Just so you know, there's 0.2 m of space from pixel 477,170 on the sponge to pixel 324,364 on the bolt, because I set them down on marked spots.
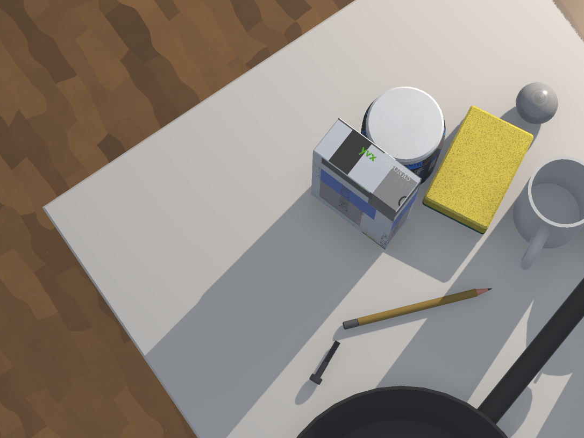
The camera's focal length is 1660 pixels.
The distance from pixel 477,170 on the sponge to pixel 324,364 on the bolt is 0.2 m.
